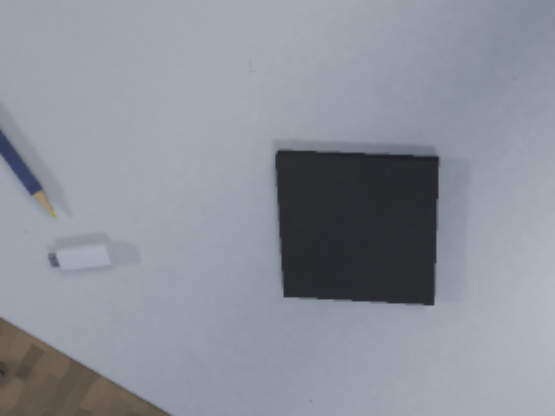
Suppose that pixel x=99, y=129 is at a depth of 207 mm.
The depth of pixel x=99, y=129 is 207 mm.
